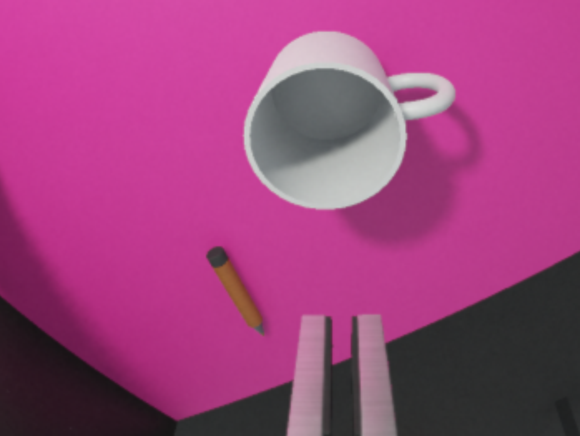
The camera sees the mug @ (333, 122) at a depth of 30.3 centimetres.
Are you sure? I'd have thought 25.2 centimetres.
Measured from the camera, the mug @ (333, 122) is 30.3 centimetres away.
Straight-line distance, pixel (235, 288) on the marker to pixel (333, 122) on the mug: 18.1 centimetres.
